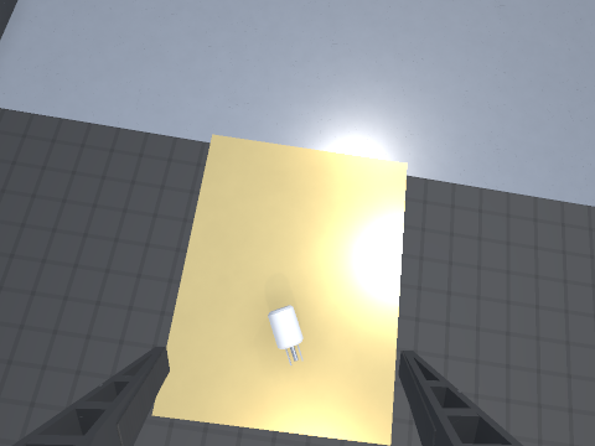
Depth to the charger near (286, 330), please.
That's 322 millimetres.
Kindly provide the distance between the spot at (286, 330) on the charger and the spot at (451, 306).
~199 millimetres
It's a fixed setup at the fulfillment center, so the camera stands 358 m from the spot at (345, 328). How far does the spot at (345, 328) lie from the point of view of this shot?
Roughly 358 millimetres. The 358 m figure must have the wrong number or unit.
